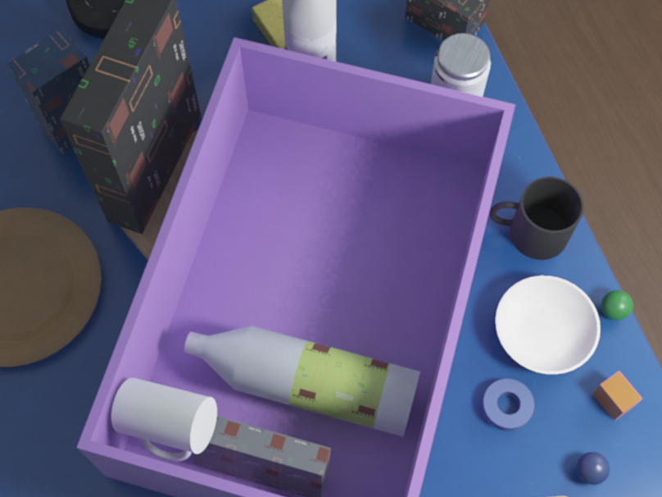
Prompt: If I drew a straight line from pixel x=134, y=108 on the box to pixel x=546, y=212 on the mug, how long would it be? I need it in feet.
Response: Roughly 2ft in a straight line.

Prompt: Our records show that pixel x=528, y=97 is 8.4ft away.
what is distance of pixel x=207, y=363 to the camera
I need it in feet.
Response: The camera is 4.8ft from pixel x=207, y=363.

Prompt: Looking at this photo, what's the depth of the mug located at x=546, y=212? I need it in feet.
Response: 5.2ft.

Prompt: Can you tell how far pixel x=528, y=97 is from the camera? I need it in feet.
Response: According to the information above, 8.4ft.

